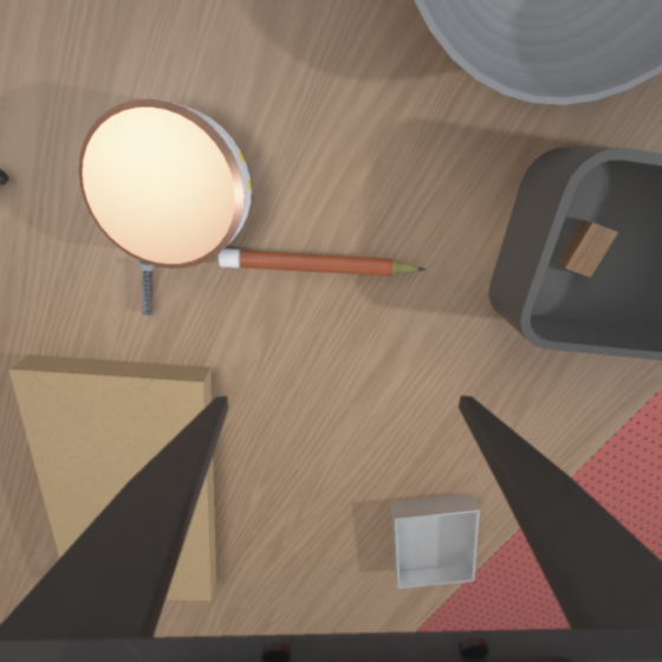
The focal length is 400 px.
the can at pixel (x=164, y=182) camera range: 8.2 in.
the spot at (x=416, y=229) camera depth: 10.1 in.
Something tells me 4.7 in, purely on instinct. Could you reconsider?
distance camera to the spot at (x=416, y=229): 10.1 in.
